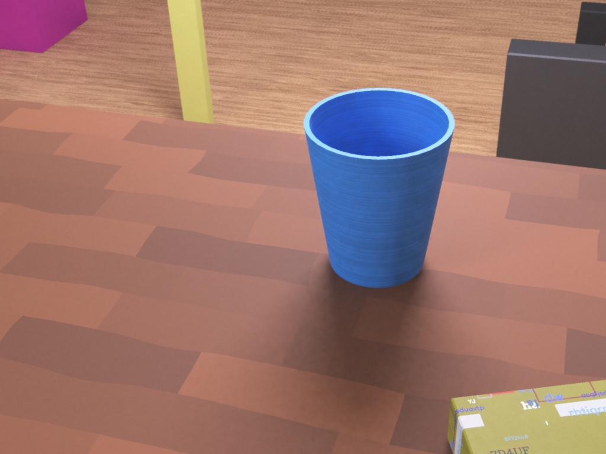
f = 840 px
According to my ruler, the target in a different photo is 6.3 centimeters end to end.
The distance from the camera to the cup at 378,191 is 45 centimeters.
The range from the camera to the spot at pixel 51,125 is 69 centimeters.
